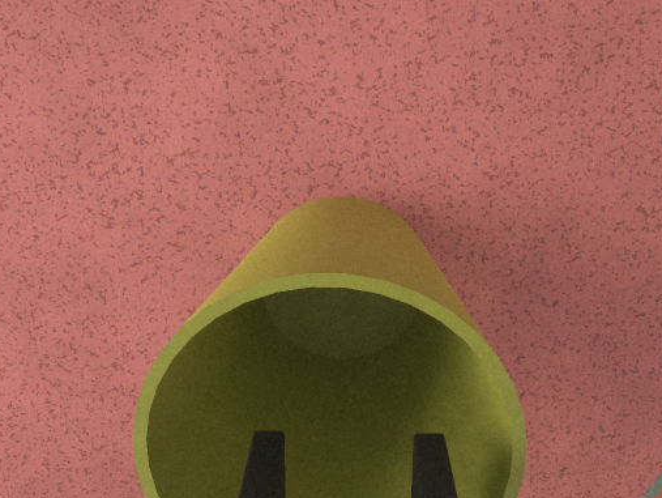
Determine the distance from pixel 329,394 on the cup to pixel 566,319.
Around 84 millimetres.

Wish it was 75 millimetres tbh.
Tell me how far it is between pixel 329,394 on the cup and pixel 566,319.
Around 84 millimetres.

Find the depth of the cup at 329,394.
Around 249 millimetres.

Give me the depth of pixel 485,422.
Around 186 millimetres.

